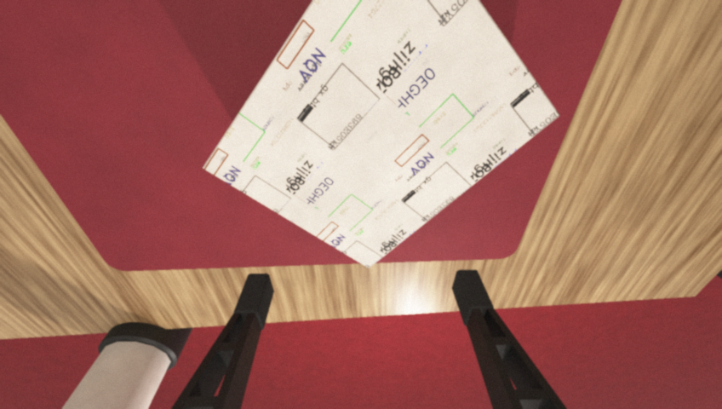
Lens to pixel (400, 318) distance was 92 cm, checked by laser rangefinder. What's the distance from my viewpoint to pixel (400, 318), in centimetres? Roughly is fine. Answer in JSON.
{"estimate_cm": 92}
